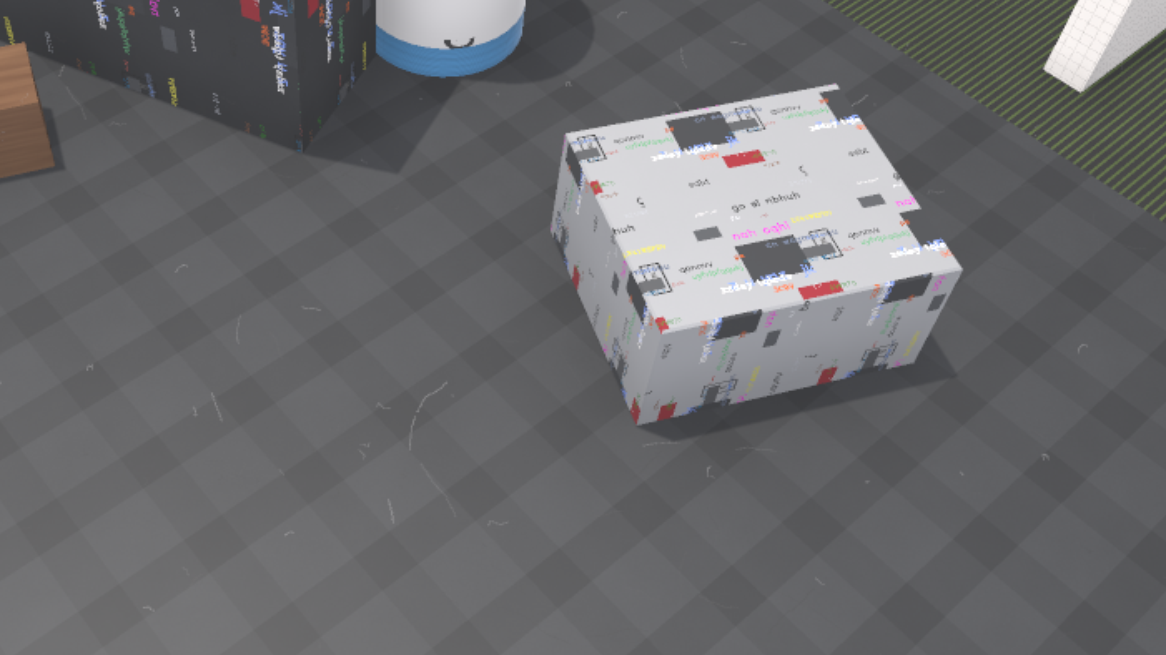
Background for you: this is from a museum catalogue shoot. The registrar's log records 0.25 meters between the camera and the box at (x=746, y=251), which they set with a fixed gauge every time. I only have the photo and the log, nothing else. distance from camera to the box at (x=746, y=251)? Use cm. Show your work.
Depth ≈ 25.0 cm (as stated)
There's nothing to calculate: the depth is 25.0 cm.
